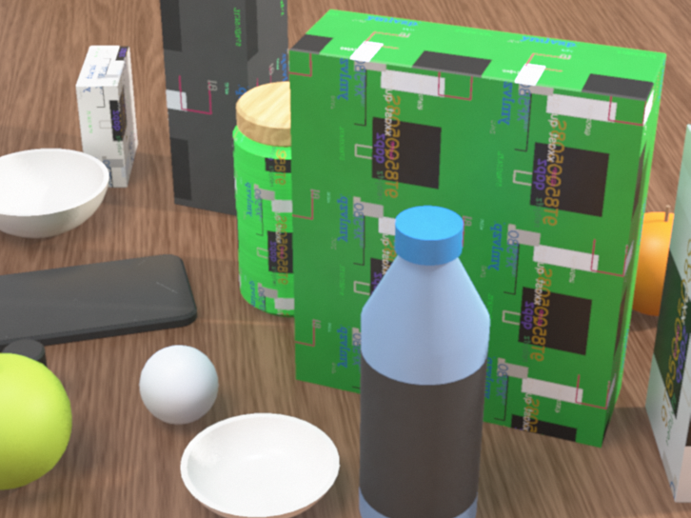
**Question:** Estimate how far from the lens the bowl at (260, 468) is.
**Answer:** Around 27.9 in.

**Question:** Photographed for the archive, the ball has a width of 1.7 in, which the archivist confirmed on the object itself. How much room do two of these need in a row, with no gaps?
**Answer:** 3.4 in.

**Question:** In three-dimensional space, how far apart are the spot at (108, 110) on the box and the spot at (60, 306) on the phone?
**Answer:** Around 7.2 in.

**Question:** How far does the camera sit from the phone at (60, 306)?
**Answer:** Around 34.3 in.

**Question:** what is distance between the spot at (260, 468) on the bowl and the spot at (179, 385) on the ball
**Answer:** Around 2.5 in.

